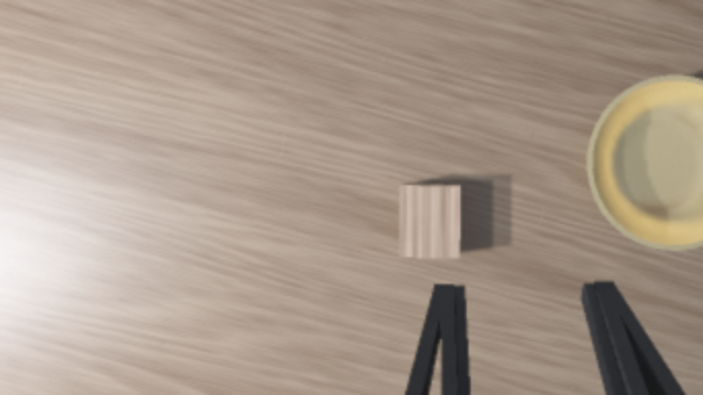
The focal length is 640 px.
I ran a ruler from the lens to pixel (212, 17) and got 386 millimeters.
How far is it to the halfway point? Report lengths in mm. 193 millimeters
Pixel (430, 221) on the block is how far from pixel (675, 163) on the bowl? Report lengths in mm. 146 millimeters
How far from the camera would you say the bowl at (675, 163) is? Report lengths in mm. 348 millimeters
